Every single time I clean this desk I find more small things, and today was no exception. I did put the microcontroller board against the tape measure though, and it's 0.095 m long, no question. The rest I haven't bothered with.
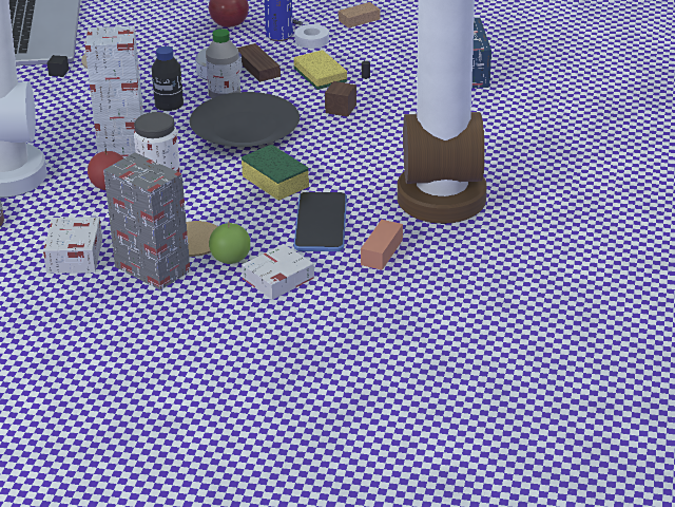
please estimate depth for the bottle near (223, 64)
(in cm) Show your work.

True size ≈ 11.5 cm
Endpoints: (220, 29), (224, 93)
Size in pixels = sqrt((224 - 220)^2 + (93 - 29)^2) = 64 px
Focal length ≈ 1520 px
Depth = focal length * true size / size in pixels = 1520 * 11.5 / 64 = 273.1 cm
